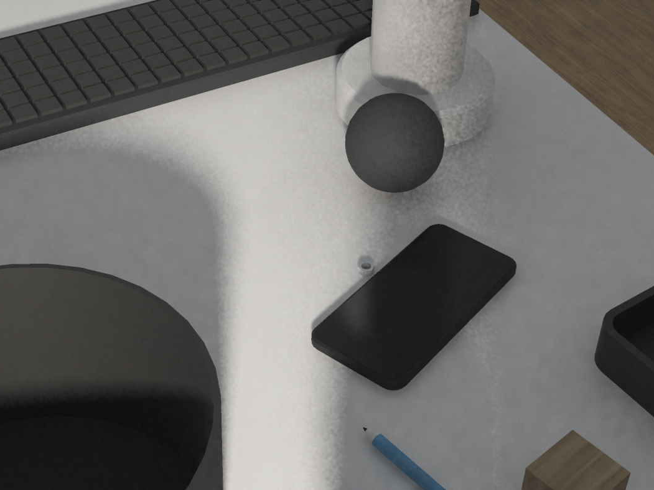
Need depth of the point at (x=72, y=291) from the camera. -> 60.9 cm
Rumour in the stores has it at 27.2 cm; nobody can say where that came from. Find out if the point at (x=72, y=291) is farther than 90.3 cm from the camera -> No
